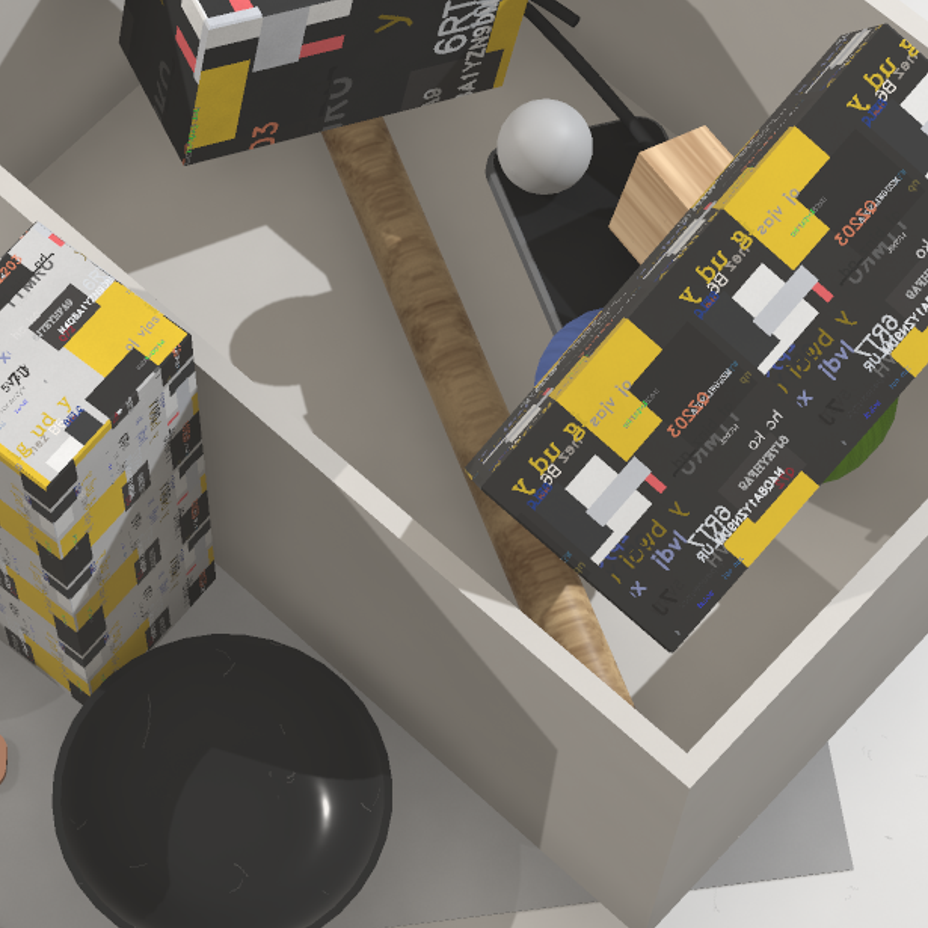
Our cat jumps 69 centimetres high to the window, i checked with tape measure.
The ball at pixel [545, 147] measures 3.3 centimetres across.
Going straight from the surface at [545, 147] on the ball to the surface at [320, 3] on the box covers 9.4 centimetres.
